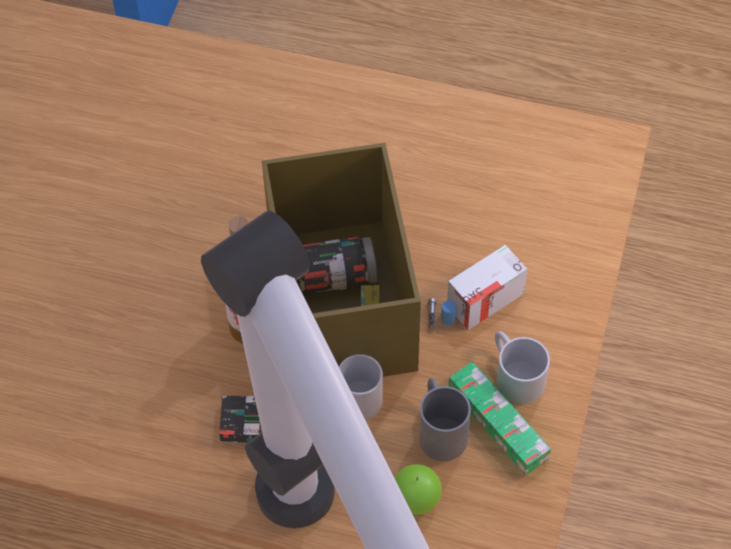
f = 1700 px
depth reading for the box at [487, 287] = 9ft
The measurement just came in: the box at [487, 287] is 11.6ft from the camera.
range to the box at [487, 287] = 11.6ft
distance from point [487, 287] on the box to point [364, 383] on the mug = 1.1ft
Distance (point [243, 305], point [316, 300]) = 3.1ft
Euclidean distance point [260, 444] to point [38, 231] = 2.9ft
